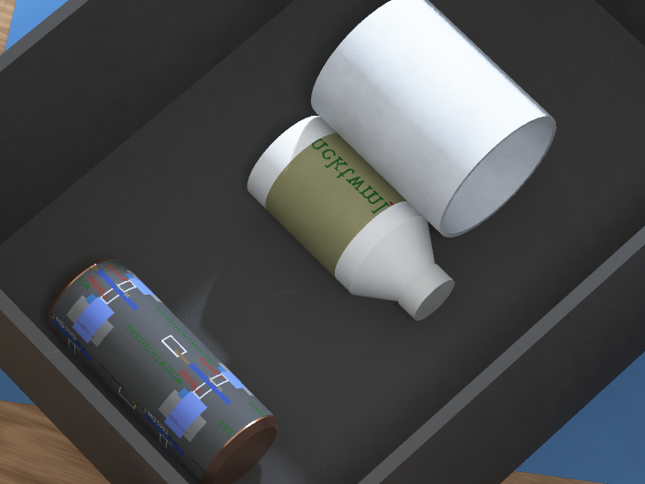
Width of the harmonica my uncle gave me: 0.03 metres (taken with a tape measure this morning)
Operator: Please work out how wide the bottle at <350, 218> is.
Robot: 0.06 metres
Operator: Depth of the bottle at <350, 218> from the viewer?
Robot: 1.55 metres
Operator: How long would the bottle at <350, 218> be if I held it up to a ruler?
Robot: 0.13 metres
